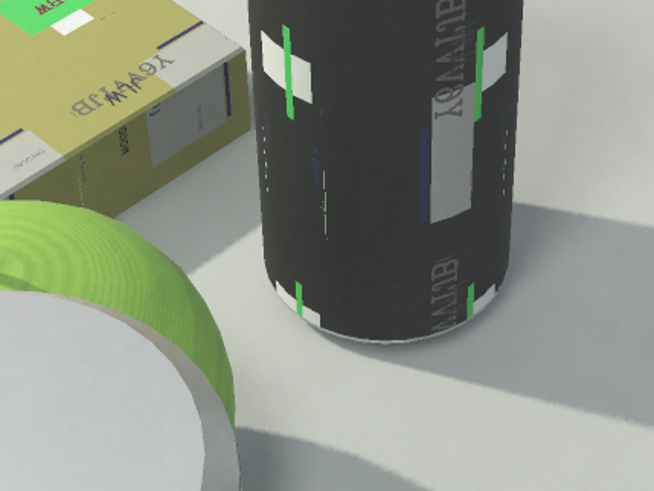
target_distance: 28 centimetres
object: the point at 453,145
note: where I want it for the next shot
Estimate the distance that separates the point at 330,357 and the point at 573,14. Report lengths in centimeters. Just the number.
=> 12.8
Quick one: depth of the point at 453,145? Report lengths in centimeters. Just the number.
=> 37.4
